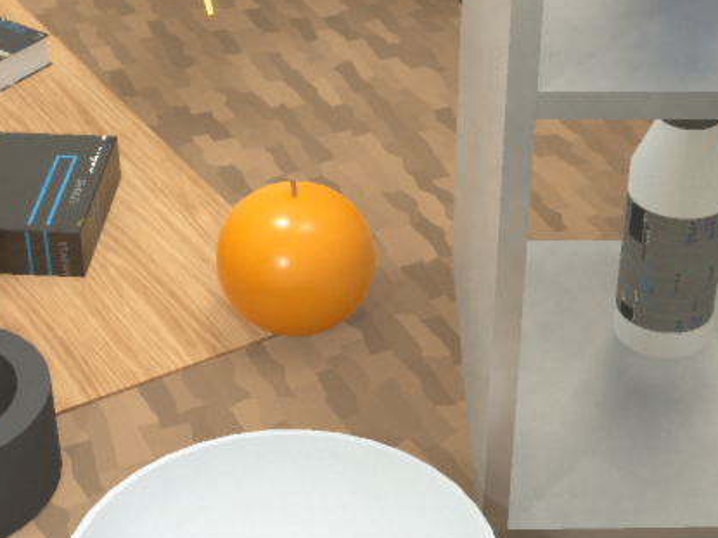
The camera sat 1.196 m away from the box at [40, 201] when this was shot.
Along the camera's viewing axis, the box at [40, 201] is 1.196 m out.
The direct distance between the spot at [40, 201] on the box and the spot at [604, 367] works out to 0.426 m.
